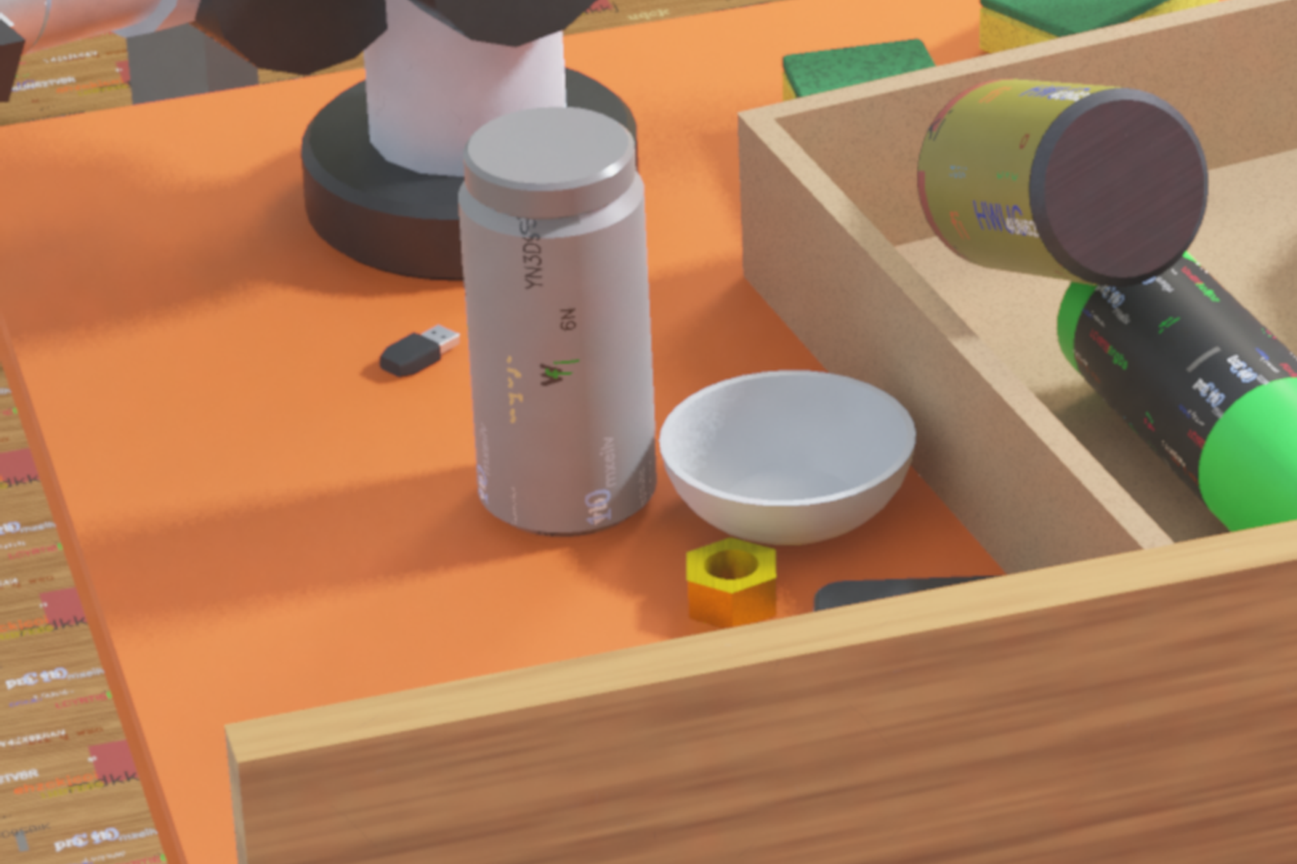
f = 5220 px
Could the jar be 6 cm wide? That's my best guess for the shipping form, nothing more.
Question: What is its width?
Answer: 7 cm

